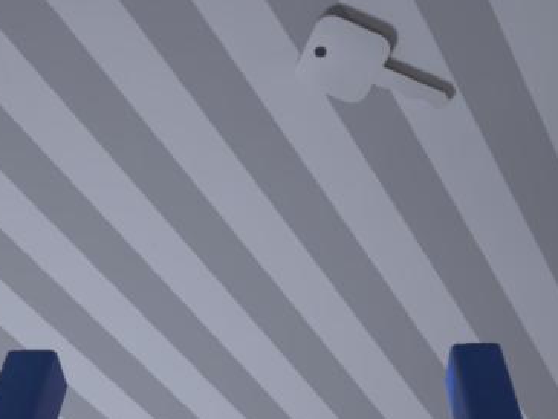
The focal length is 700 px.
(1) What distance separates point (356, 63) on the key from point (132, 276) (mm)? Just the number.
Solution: 135
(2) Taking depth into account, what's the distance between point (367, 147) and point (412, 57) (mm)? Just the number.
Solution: 38
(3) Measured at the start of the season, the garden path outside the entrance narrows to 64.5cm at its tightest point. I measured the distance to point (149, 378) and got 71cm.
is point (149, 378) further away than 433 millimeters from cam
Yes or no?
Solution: Yes.
